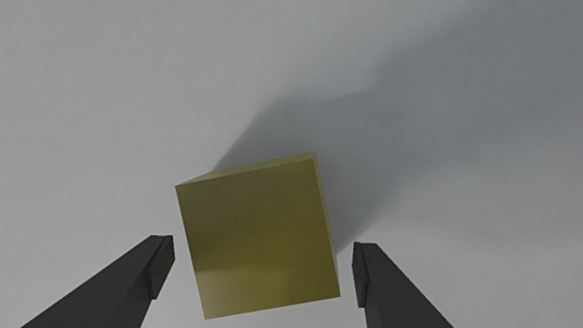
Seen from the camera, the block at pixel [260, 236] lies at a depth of 5 inches.
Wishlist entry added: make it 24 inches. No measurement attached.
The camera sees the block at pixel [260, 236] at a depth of 5 inches.
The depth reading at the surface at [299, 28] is 6 inches.
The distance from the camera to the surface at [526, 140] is 6 inches.
